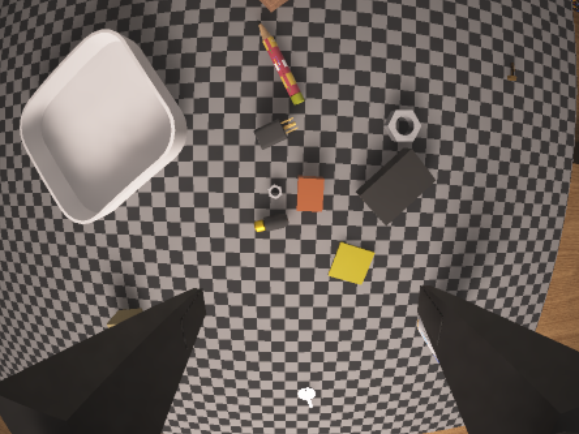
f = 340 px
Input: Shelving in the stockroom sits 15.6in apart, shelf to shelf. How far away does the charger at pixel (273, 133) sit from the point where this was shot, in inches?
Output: 14.8in
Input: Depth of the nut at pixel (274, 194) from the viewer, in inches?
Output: 16.8in
